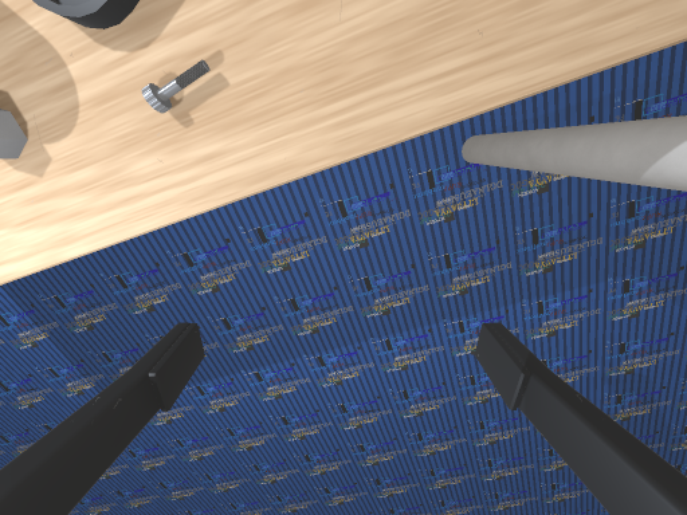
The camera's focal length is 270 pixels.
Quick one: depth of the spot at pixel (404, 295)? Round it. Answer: 1.17 m.
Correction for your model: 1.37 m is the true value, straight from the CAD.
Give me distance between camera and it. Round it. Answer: 1.37 m.
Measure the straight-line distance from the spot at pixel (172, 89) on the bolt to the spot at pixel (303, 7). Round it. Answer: 0.14 m.
